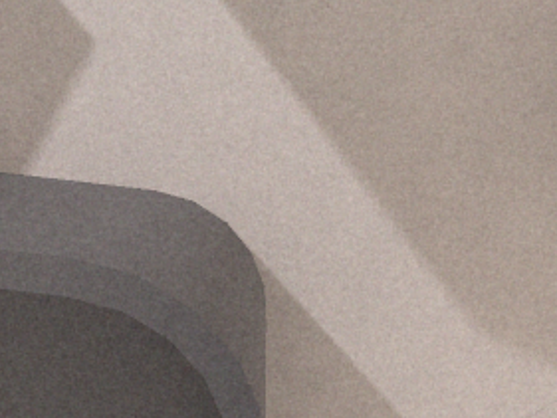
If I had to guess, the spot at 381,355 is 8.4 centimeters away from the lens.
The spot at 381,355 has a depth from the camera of 15.6 centimeters.
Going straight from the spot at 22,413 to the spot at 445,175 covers 13.5 centimeters.
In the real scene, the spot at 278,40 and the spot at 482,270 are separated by 8 centimeters, point to point.
